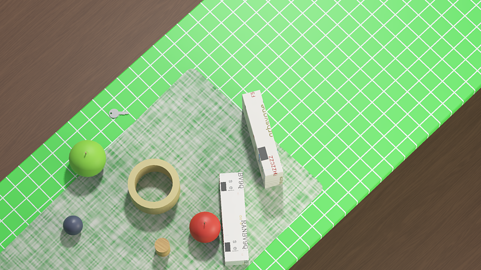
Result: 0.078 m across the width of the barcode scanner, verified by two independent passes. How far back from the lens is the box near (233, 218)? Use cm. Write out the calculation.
Real size ~ 4.7 cm
Endpoints: (222, 219), (245, 218)
Apparent size = sqrt((245 - 222)**2 + (219 - 218)**2) = 23 px
Focal length ~ 1910 px
Distance = focal length * real size / apparent size = 1910 * 4.7 / 23 = 390.3 cm
